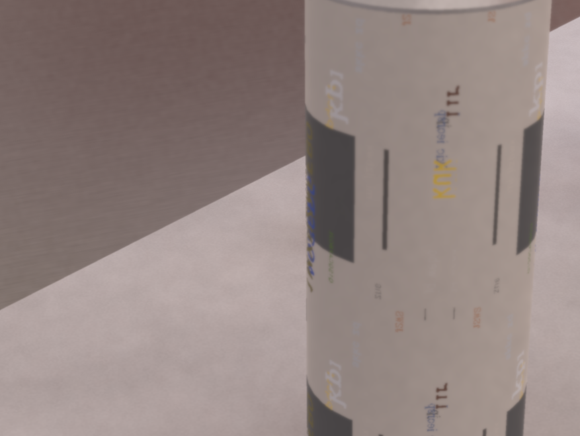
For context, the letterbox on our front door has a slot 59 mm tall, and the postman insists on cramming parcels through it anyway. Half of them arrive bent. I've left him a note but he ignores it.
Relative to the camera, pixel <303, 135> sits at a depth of 2068 mm.
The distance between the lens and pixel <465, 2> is 296 mm.
